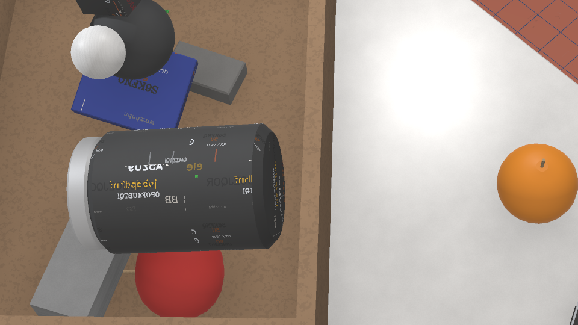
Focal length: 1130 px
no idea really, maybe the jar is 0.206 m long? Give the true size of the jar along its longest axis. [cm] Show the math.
Distance from the camera ≈ 78.6 cm
Edges: (66, 192), (284, 185)
Size in pixels = √((284 - 66)² + (192 - 185)²) = 218 px
Physical size = distance from the camera × size in pixels / focal length = 78.6 × 218 / 1130 = 15.2 cm
